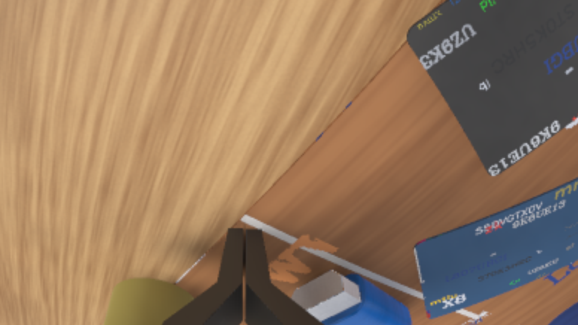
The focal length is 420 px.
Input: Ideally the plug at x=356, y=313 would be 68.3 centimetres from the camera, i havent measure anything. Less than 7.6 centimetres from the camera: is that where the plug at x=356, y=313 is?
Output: no
